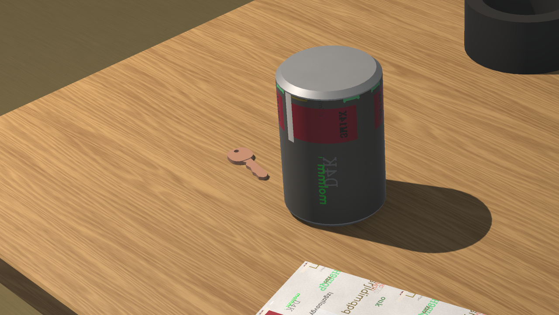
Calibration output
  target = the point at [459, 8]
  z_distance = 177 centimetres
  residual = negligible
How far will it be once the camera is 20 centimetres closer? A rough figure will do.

157 centimetres.

